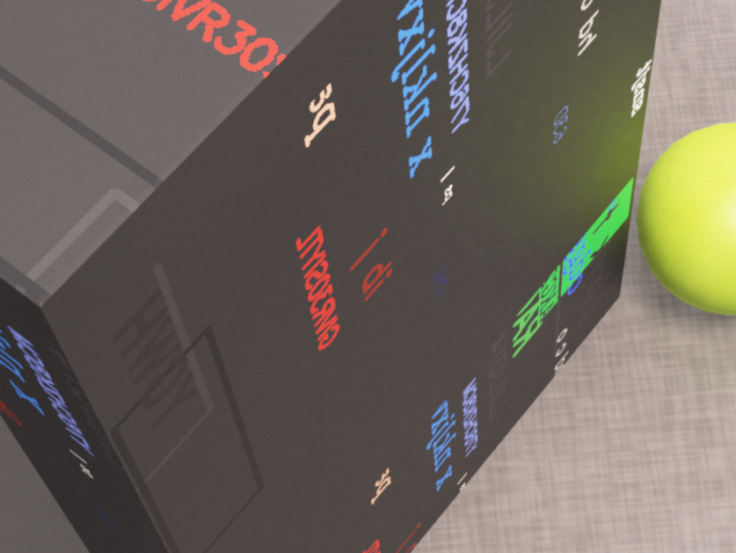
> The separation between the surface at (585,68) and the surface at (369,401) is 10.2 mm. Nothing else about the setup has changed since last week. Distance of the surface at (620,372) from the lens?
Maybe 59.2 centimeters.
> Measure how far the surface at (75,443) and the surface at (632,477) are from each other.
Looks like 26.5 centimeters.
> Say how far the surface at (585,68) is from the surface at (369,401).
I think there's been a mix-up: it looks like 10.2 centimeters, not 10.2 mm.
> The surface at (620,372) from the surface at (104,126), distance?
Straight line: 33.3 centimeters.
